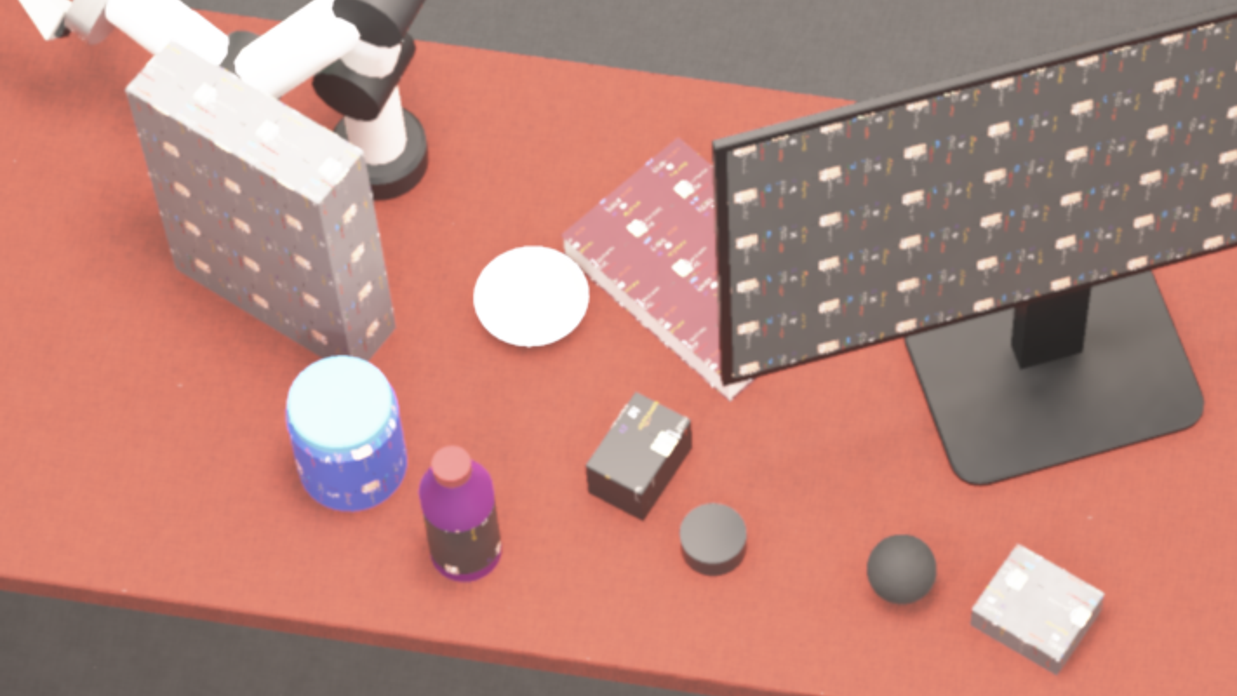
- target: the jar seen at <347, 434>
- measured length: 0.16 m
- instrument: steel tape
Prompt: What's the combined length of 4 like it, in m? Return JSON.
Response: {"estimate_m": 0.64}

